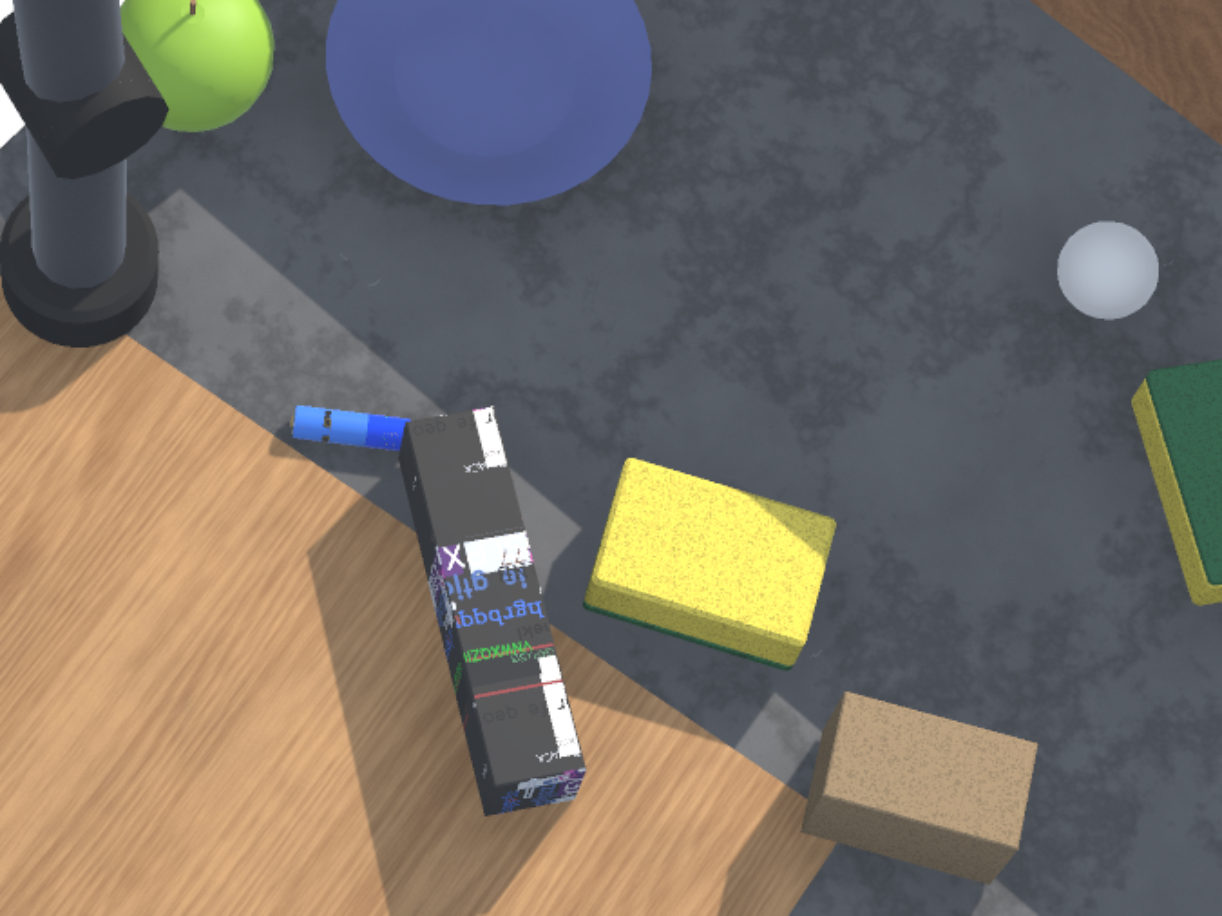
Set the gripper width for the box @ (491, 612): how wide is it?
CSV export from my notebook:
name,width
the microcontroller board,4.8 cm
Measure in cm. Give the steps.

Depth ≈ 152.5 cm
Edge pixels: (438, 623), (541, 598)
Size in pixels = √((541 - 438)² + (623 - 598)²) = 106 px
Focal length ≈ 3700 px
Physical size = depth × size in pixels / focal length = 152.5 × 106 / 3700 = 4.4 cm
